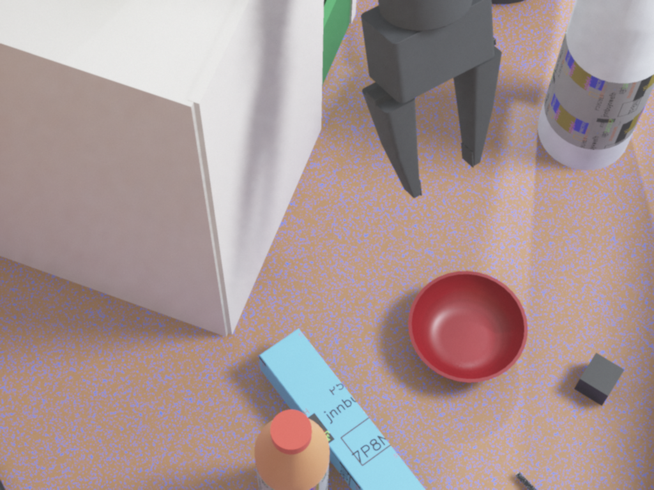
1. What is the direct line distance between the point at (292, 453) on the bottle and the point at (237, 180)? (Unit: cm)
Approximately 20.7cm.
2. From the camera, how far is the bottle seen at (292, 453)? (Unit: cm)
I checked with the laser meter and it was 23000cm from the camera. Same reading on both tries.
About 96.8cm, going by the photo. Is 23000cm a typo?
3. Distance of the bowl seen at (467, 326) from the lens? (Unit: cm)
Approximately 118.9cm.
